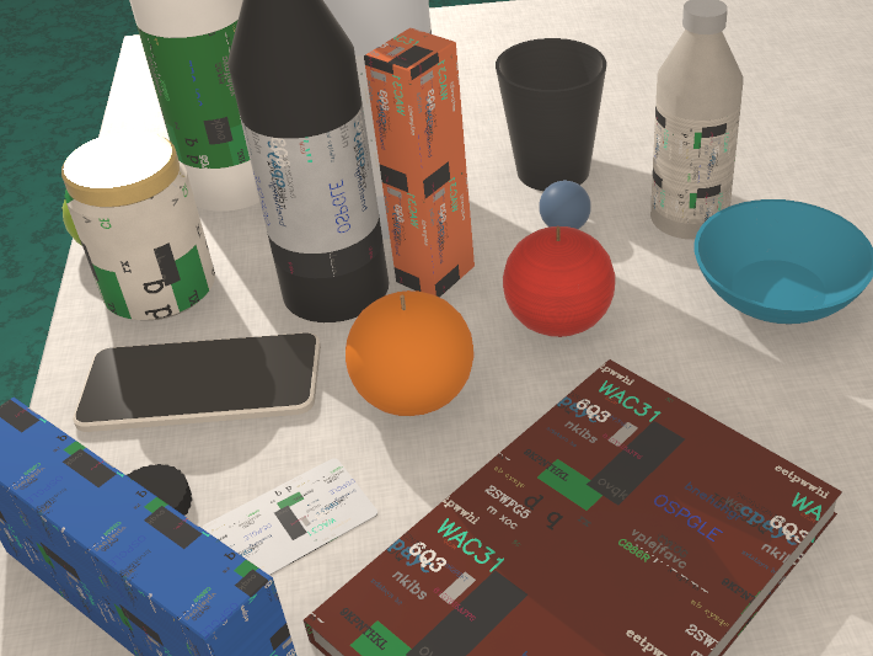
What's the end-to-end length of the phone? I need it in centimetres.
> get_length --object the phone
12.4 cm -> 12.4 cm, as you mentioned.
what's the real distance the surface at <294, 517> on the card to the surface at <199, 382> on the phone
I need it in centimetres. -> I get 10.9 cm.
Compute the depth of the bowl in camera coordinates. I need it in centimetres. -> It's 66.4 cm away.
